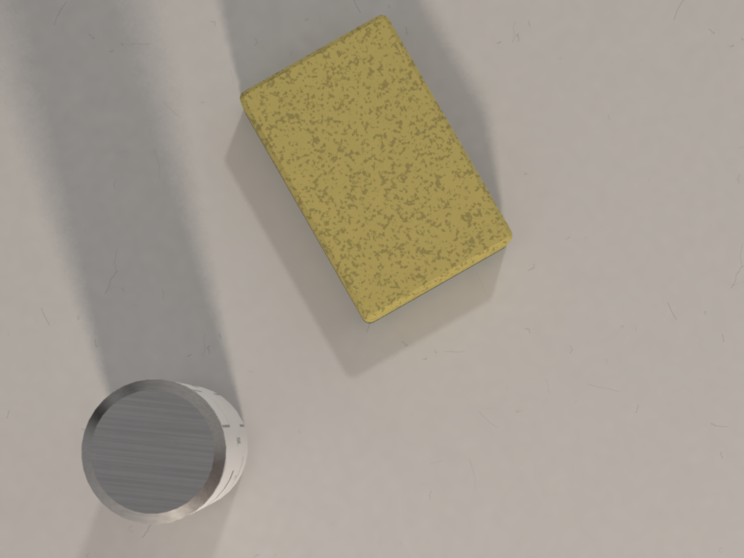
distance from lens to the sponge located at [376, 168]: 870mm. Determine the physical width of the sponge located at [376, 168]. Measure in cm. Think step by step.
Distance = 87.0 cm (as stated)
Edges: (301, 211), (450, 126)
Size in the image = √((450 - 301)² + (211 - 126)²) = 172 px
Focal length ≈ 1940 px
Real size = distance · size in the image / focal length = 87.0 · 172 / 1940 = 7.7 cm
